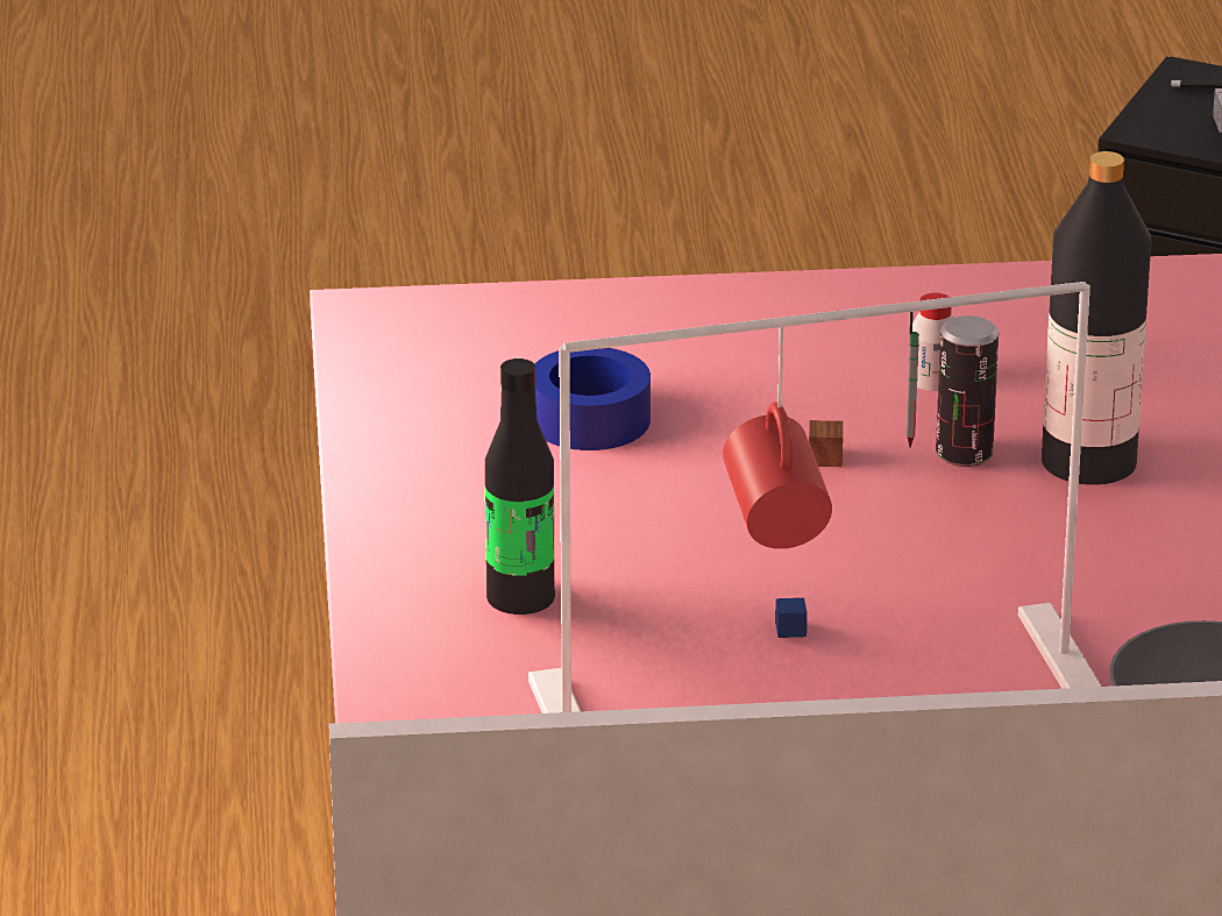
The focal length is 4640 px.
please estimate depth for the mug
3.77 m or so.
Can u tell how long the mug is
Around 0.11 m long.
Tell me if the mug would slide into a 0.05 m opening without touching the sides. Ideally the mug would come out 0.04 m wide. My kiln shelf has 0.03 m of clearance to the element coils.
No
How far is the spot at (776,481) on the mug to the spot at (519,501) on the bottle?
Estimated: 0.31 m.
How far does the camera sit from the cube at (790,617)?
Roughly 4.01 m from the viewpoint.
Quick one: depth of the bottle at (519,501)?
It's roughly 3.99 m from the lens.
